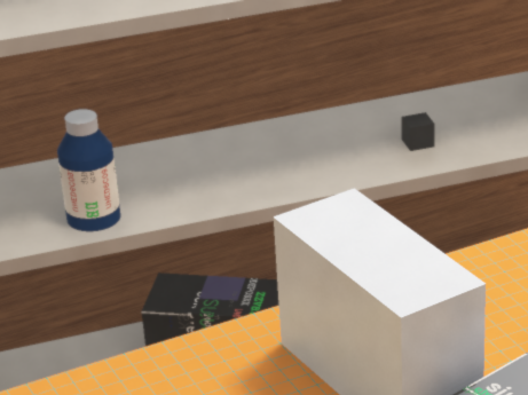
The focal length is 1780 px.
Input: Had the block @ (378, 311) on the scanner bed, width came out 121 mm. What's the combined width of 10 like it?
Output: 1210 mm
